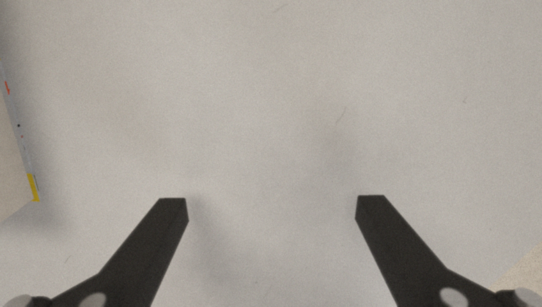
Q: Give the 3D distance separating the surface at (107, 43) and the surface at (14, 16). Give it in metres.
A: 0.028 metres.
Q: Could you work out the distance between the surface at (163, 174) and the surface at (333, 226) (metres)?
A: 0.076 metres.
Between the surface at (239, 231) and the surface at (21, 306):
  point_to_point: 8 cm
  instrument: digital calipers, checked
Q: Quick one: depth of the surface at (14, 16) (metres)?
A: 0.087 metres.
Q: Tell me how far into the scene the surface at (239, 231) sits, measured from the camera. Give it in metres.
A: 0.126 metres.
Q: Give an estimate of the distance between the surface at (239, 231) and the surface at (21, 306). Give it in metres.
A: 0.08 metres.
